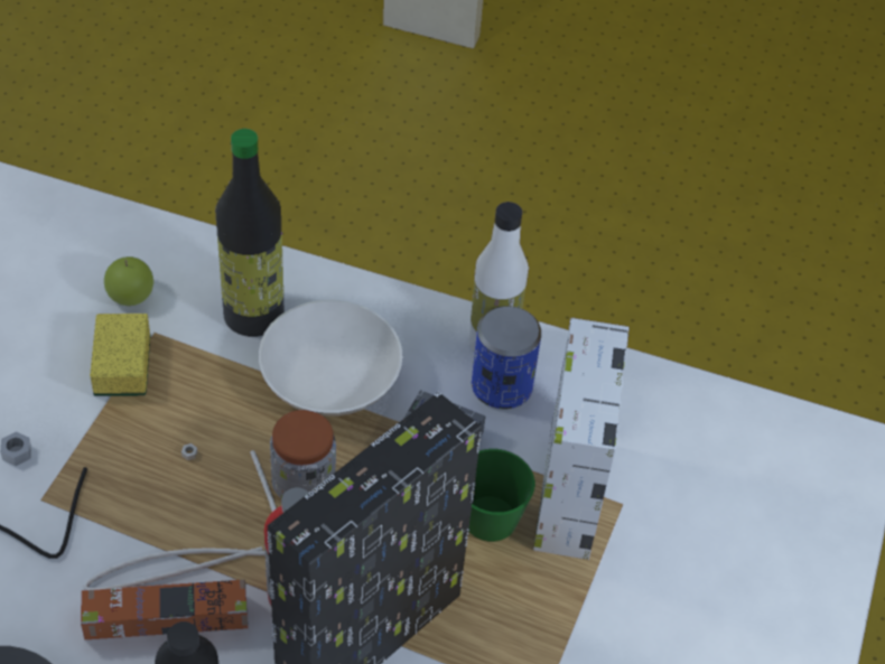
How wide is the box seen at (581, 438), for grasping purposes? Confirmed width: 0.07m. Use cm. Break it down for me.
Physical size = 7.0 cm (your figure)
Answer: 7.0 cm
